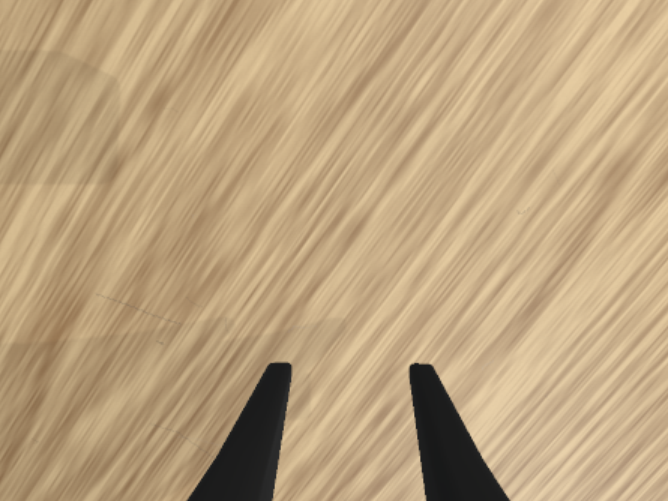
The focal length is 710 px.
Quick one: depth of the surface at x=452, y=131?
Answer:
0.21 meters
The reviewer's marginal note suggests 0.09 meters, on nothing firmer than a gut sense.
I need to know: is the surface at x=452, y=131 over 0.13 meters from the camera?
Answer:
yes
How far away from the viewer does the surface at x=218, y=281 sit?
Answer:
0.22 meters
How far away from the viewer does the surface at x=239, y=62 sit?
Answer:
0.2 meters
